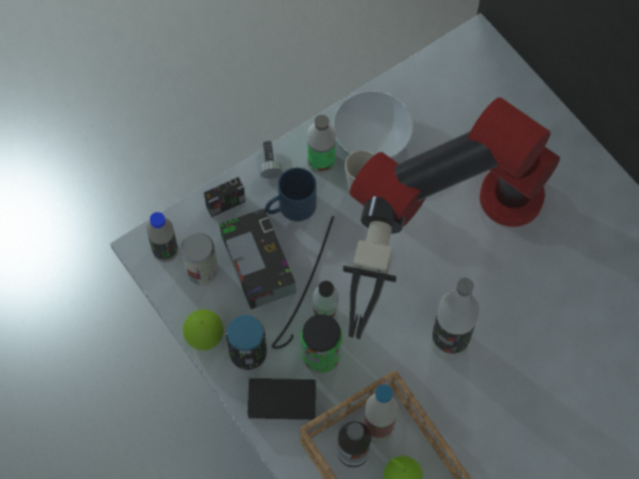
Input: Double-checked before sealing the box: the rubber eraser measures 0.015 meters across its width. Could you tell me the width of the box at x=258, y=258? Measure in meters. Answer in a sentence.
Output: It's about 0.1 meters across.
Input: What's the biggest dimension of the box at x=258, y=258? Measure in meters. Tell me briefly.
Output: Maybe 0.18 meters.
